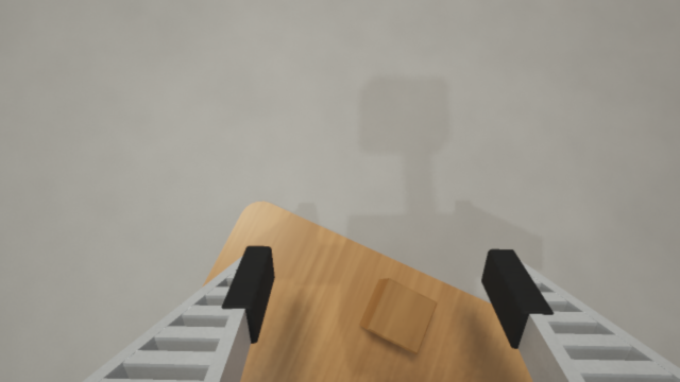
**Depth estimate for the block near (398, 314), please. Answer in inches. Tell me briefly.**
The depth at the block near (398, 314) is 6.2 inches.

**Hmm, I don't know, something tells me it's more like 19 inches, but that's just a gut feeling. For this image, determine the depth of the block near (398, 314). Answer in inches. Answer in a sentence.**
Seen from the camera, the block near (398, 314) lies at a depth of 6.2 inches.

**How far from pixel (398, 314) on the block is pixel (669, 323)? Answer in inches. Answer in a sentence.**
In the real scene, pixel (398, 314) on the block and pixel (669, 323) are separated by 6.2 inches, point to point.

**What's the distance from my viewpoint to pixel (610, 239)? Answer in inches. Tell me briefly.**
In camera coordinates, pixel (610, 239) has a depth of 8.1 inches.

